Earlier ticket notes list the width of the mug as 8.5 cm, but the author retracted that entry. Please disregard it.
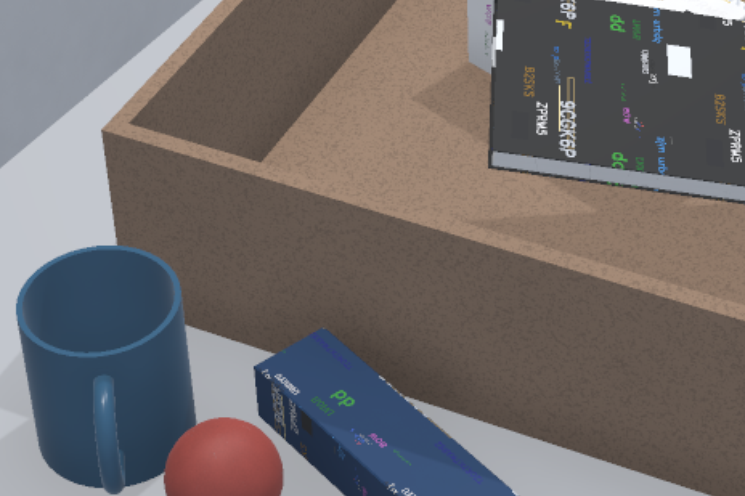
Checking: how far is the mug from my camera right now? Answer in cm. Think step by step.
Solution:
Physical size: about 7.8 cm
Edges: (28, 383), (189, 355)
Apparent size = sqrt((189 - 28)^2 + (383 - 355)^2) = 163 px
Focal length: about 2450 px
Depth = focal length * physical size / apparent size = 2450 * 7.8 / 163 = 117.2 cm
